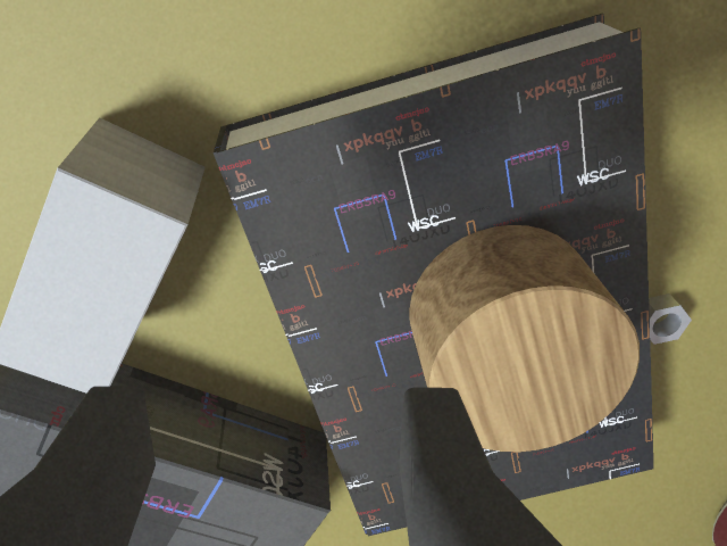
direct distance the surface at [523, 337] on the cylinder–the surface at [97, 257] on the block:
11.8 centimeters
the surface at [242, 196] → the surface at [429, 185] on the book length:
5.5 centimeters
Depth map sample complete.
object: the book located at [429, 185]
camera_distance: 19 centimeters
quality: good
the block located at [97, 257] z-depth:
17.1 centimeters
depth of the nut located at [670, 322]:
25.2 centimeters
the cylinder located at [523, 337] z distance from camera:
17.5 centimeters
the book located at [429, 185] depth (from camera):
19 centimeters
